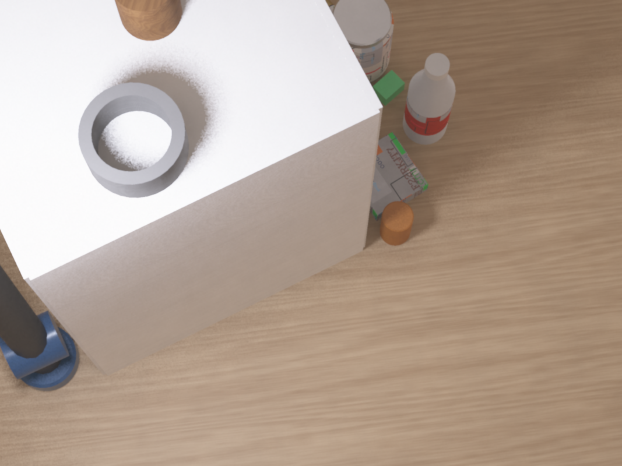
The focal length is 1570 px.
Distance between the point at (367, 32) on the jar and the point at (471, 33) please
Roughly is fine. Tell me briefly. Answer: About 0.2 metres.
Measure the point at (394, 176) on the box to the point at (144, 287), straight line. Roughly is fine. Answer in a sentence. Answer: I'd say 0.5 metres.
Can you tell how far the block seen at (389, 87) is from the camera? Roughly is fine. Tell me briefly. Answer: Around 2.1 metres.
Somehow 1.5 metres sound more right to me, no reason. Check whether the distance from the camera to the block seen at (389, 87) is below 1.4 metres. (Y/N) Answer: N
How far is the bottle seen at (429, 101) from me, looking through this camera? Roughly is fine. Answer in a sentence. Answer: The bottle seen at (429, 101) sits about 2 metres away.
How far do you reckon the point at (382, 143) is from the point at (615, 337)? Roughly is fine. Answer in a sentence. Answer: The distance is about 0.4 metres.
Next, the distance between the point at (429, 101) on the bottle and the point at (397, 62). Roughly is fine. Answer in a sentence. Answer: I get 0.2 metres.
